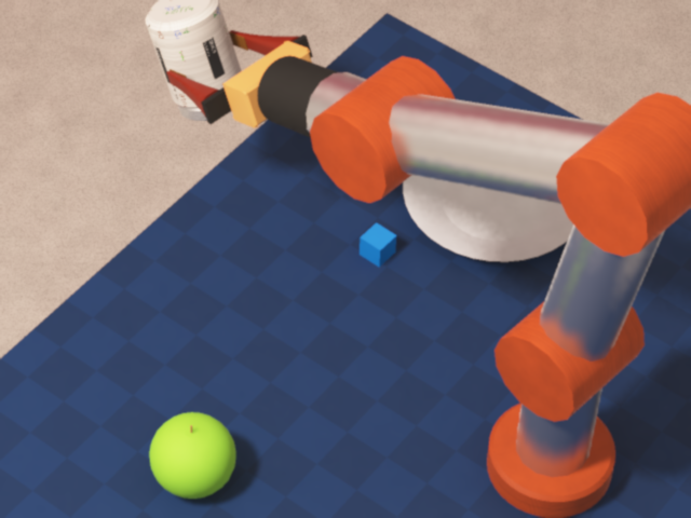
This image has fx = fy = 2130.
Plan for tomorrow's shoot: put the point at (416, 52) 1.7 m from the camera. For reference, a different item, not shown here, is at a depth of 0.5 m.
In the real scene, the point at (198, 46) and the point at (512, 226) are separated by 0.4 m, point to point.
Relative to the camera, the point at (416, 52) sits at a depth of 2.4 m.
